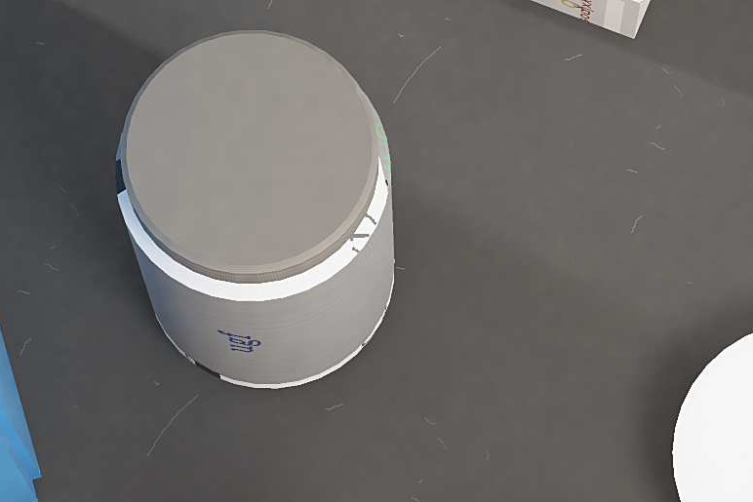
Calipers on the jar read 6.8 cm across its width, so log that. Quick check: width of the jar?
6.8 cm

